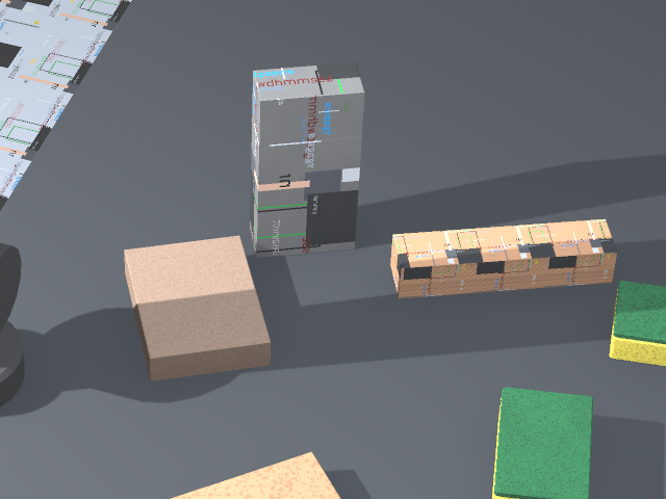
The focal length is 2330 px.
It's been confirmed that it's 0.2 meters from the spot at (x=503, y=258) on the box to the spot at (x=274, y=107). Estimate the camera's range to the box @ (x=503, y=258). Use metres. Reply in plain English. That's 1.65 meters.
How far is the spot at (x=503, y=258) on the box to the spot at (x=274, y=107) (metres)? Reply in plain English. I get 0.2 meters.
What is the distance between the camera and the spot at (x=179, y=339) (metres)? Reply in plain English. 1.59 meters from the camera.
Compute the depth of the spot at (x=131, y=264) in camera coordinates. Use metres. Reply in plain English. The depth is 1.64 meters.
